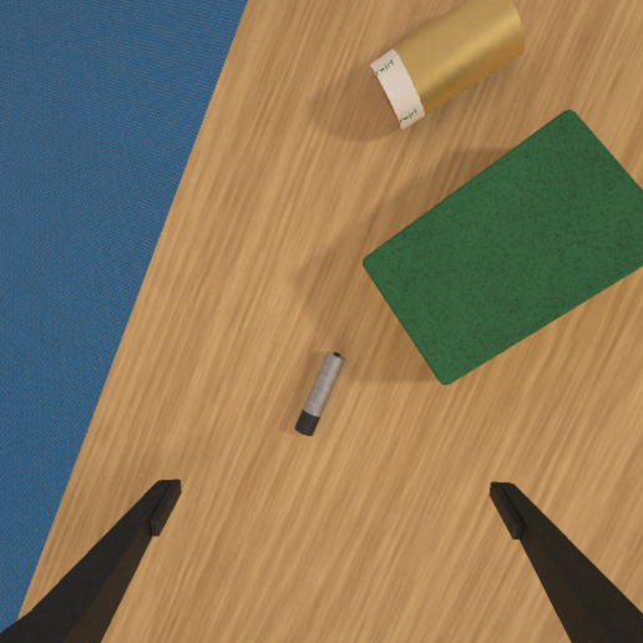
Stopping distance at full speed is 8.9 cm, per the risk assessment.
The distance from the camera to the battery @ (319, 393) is 23.4 cm.
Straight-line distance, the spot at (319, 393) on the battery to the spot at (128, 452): 13.7 cm.
